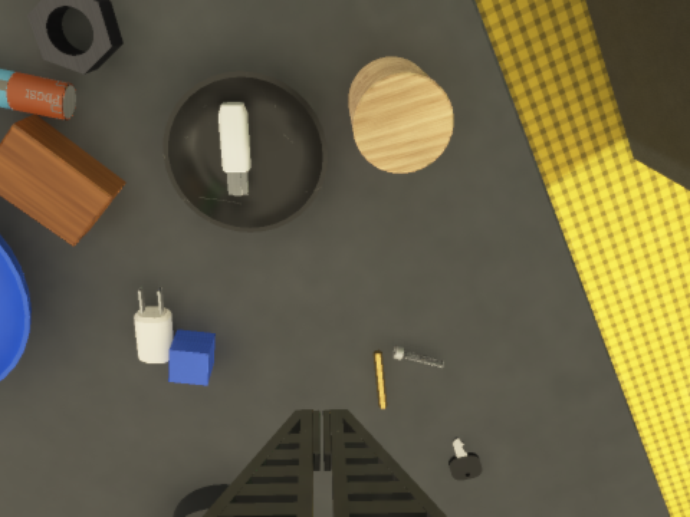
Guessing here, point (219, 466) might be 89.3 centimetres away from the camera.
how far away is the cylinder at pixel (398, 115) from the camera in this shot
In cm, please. roughly 28 centimetres
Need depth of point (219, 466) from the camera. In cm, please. roughly 46.2 centimetres
